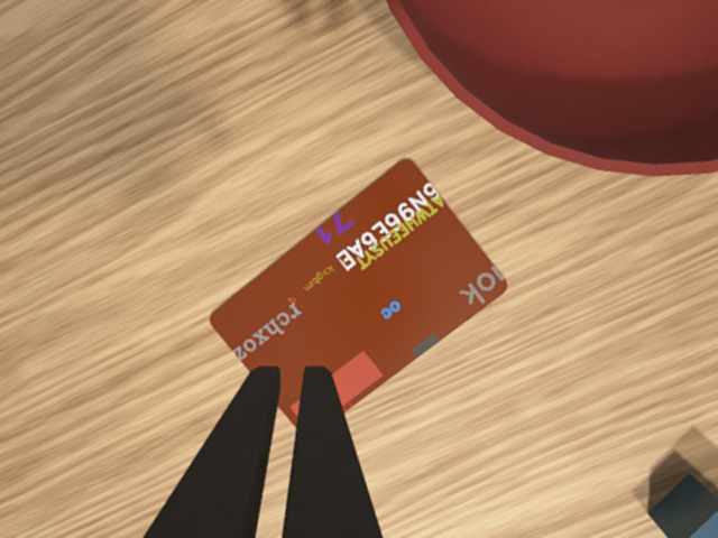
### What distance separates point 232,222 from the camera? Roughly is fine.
around 7 inches

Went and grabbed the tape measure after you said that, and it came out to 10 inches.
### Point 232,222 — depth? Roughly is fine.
10 inches

